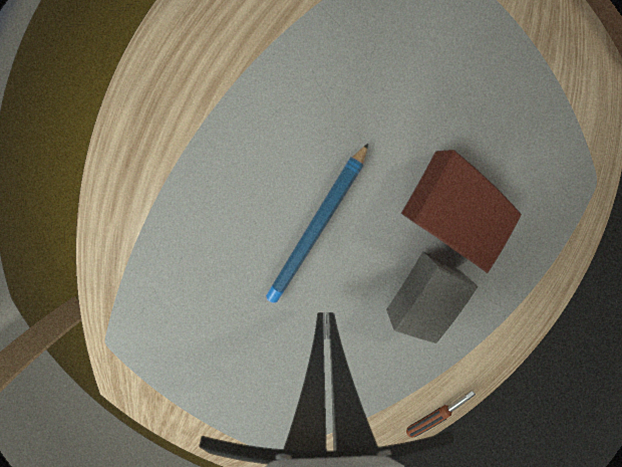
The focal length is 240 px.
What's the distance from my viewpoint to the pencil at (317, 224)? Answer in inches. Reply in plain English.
The camera sees the pencil at (317, 224) at a depth of 5.4 inches.

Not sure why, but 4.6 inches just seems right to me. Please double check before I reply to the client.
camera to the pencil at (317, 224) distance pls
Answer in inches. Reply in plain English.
Measured from the camera, the pencil at (317, 224) is 5.4 inches away.

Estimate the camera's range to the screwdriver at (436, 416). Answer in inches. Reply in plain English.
The screwdriver at (436, 416) is at a depth of 7.4 inches.

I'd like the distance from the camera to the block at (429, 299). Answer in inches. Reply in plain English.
The distance from the camera to the block at (429, 299) is 5 inches.

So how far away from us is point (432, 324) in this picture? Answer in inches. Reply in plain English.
Point (432, 324) sits 5.2 inches from the camera.

